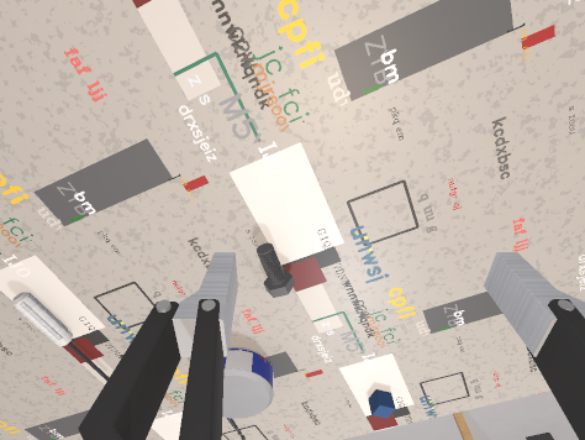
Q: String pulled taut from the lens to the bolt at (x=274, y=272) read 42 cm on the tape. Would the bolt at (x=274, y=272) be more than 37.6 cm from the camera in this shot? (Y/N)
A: Y
